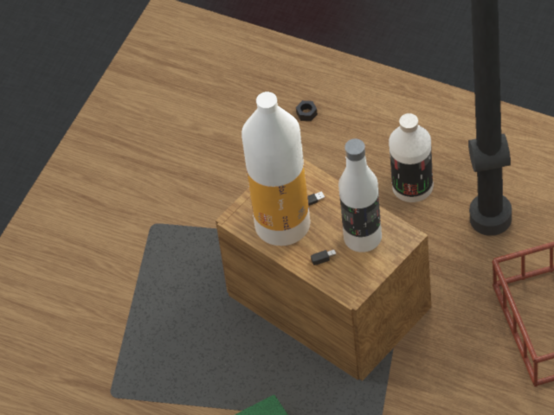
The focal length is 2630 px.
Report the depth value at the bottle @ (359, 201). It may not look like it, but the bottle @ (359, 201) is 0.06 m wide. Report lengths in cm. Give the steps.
True span = 6.0 cm (as stated)
Edge pixels: (339, 197), (377, 194)
Span in the image = sqrt((377 - 339)^2 + (197 - 194)^2) = 38 px
Distance = focal length * true span / span in the image = 2630 * 6.0 / 38 = 415.3 cm
